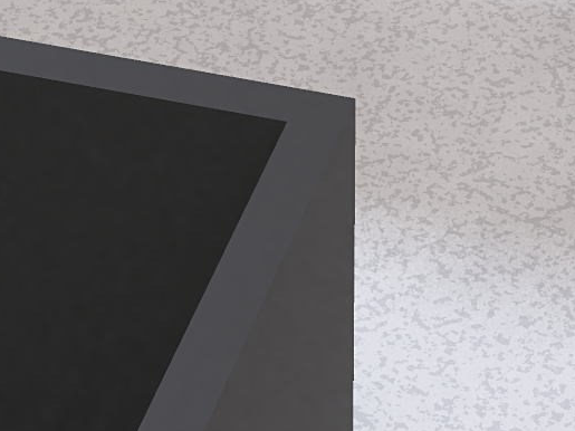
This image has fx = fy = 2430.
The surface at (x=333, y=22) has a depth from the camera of 597 mm.
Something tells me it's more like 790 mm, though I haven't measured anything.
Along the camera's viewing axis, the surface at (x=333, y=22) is 597 mm out.
